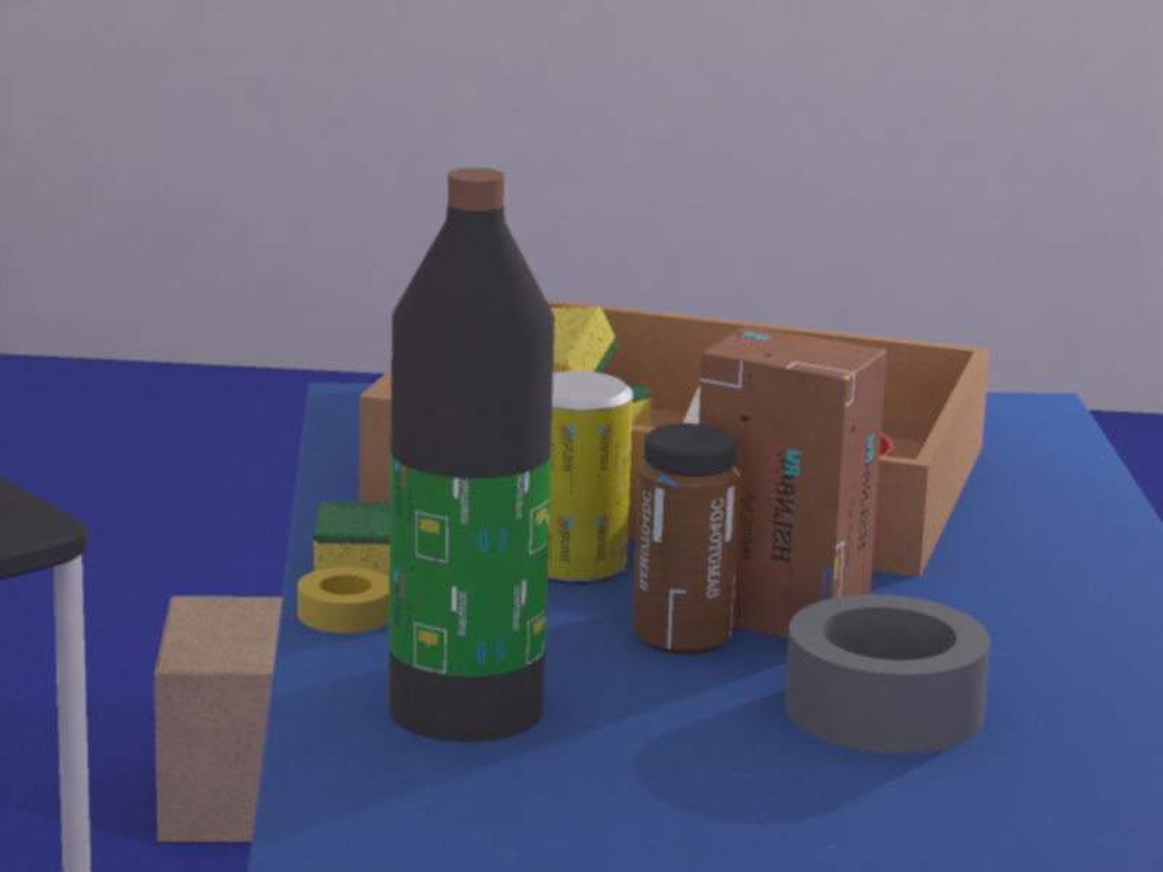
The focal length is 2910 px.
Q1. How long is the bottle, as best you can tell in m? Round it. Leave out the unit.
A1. 0.3

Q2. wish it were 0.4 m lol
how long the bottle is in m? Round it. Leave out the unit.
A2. 0.3

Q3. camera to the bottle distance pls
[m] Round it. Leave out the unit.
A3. 1.6

